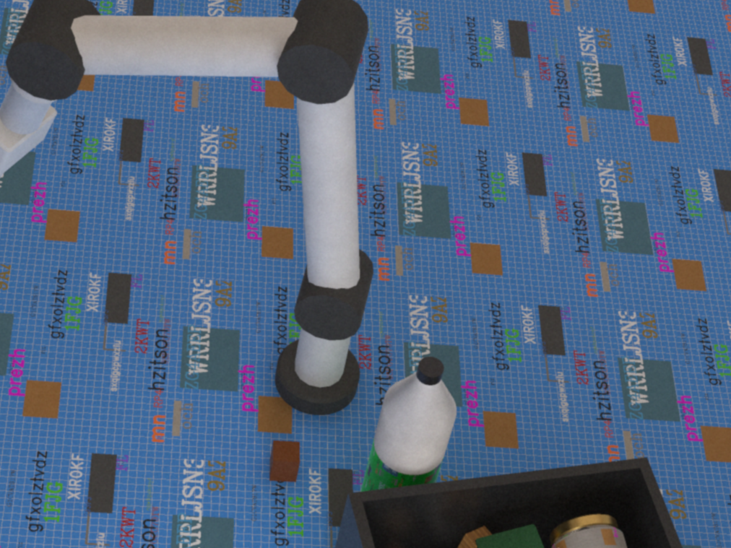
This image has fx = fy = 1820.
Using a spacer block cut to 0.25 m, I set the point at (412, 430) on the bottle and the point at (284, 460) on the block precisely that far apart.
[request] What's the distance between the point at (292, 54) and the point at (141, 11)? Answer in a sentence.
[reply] The segment joining the point at (292, 54) and the point at (141, 11) has a length of 0.99 m.
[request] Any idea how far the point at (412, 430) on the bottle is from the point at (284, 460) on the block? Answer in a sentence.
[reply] The 3D distance between the point at (412, 430) on the bottle and the point at (284, 460) on the block comes to 0.25 m.
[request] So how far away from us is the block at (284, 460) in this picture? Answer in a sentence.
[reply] Along the camera's viewing axis, the block at (284, 460) is 2.35 m out.
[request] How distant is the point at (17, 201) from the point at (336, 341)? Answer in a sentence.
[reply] Taking depth into account, the point at (336, 341) and the point at (17, 201) are 0.56 m apart.
